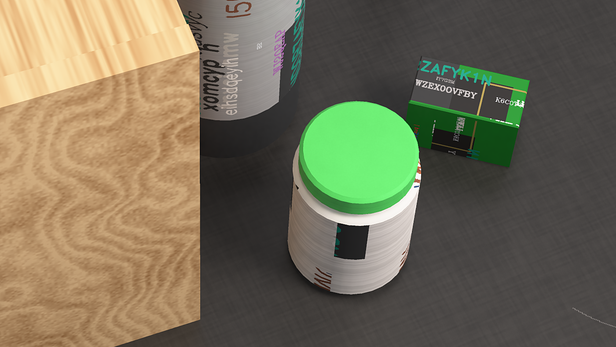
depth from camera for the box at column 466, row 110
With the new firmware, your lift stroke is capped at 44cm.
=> Approximately 117cm.
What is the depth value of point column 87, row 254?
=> Approximately 104cm.
